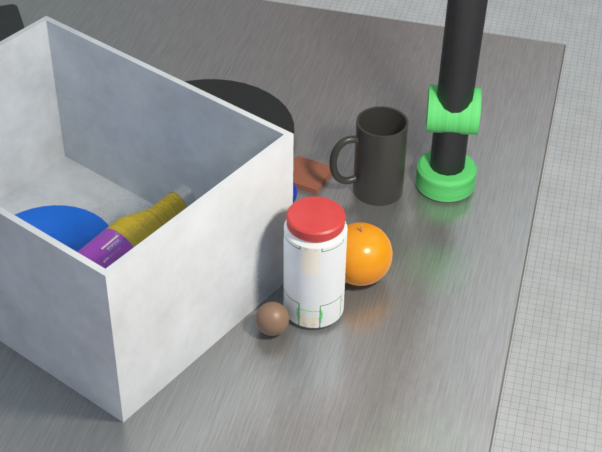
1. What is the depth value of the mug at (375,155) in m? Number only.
1.62
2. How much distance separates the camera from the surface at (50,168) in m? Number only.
1.72
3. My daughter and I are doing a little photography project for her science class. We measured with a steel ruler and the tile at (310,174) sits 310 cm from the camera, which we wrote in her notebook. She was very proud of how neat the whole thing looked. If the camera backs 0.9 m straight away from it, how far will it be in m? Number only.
4
